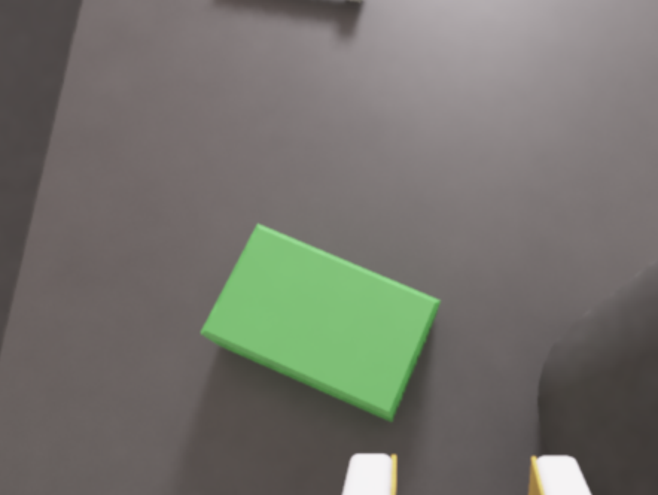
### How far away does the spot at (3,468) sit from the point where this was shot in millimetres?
226 mm.

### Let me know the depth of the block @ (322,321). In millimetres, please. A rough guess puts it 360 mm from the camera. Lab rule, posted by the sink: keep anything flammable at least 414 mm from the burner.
206 mm.

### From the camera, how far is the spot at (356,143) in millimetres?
247 mm.

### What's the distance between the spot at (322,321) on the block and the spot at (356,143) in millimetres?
72 mm.

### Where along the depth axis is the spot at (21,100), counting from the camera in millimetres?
1323 mm.

